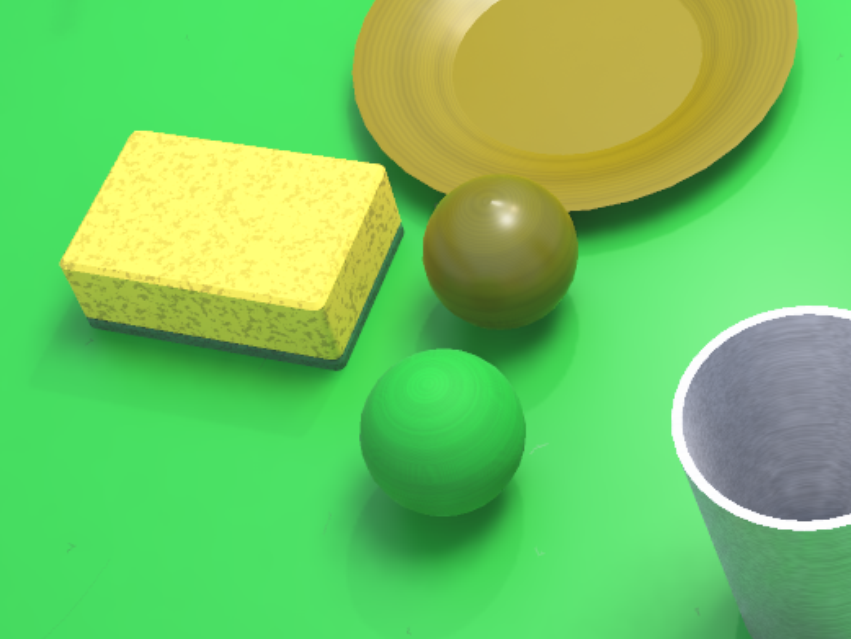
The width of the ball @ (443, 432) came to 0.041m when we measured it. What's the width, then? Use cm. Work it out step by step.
Physical size ~ 4.1 cm (from the question)
There's nothing to calculate: the width is 4.1 cm.
